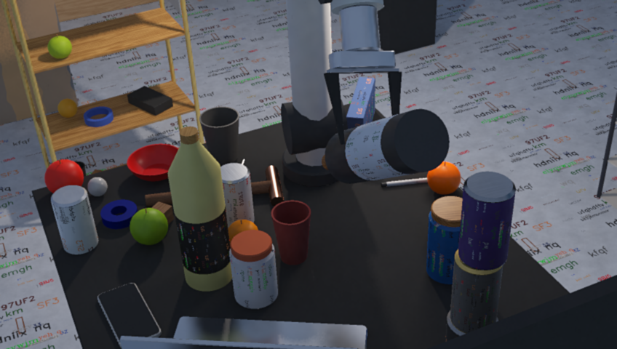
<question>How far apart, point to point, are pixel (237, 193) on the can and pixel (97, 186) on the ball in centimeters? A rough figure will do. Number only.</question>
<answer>33</answer>
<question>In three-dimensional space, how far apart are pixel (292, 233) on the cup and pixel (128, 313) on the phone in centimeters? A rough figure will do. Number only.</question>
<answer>32</answer>
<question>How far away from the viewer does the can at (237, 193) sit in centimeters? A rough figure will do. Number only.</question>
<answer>159</answer>
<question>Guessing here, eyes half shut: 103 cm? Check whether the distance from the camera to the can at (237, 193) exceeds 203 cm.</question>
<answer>Nope</answer>
